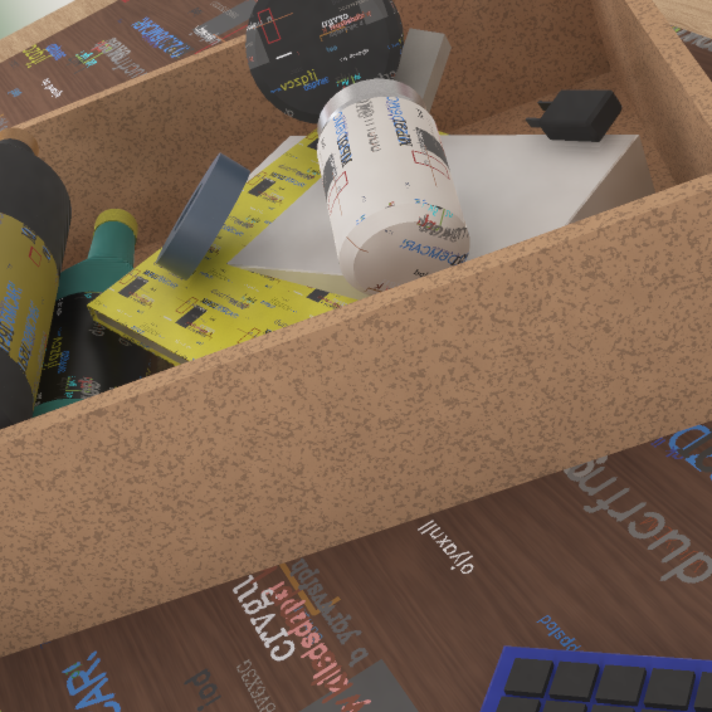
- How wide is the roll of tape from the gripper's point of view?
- 2.2 centimeters
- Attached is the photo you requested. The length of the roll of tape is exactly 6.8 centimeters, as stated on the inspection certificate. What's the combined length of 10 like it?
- 68 centimeters
